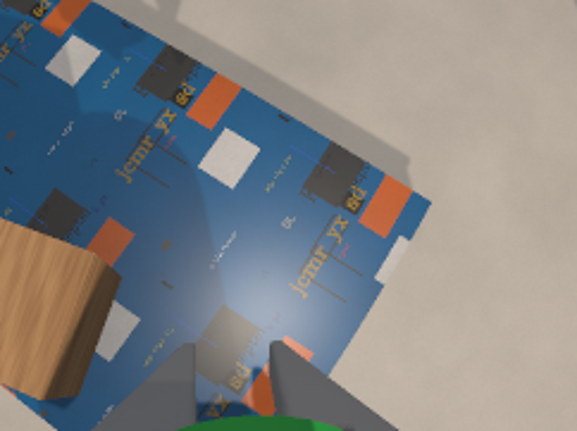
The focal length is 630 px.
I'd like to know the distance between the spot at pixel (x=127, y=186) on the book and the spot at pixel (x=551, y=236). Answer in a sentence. The distance is about 0.18 m.
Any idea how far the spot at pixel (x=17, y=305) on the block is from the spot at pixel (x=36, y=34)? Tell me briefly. Estimated: 0.13 m.
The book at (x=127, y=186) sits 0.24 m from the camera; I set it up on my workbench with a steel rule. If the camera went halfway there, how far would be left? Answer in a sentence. It works out to 0.12 m.
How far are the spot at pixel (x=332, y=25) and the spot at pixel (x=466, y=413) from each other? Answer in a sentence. It comes to 0.18 m.
